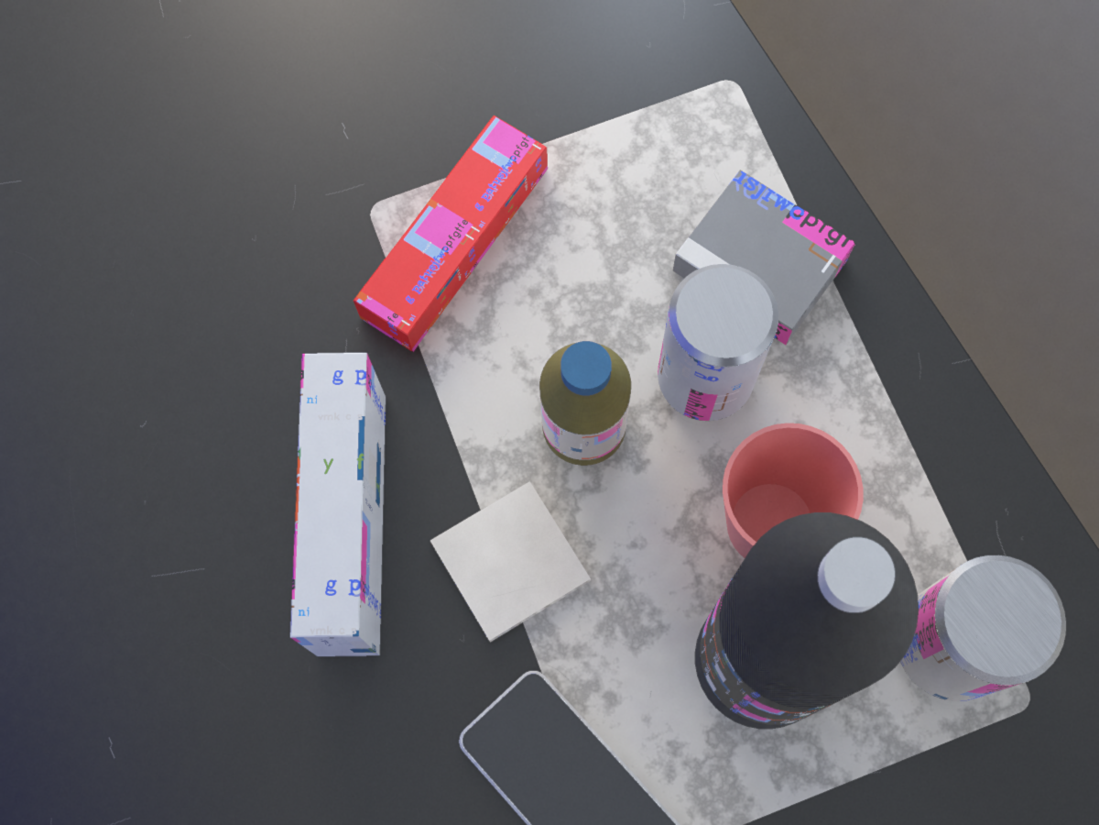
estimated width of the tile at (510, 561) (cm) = 7.6
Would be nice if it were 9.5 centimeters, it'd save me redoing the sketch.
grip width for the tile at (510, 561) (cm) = 7.6
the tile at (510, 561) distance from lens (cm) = 90.1
